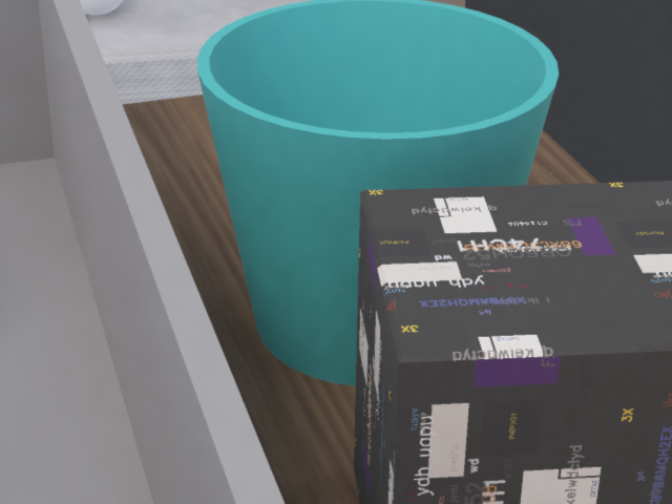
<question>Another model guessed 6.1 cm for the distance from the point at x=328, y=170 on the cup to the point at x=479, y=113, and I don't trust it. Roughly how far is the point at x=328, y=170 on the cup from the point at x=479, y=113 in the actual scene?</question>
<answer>Roughly 7.7 cm in a straight line.</answer>
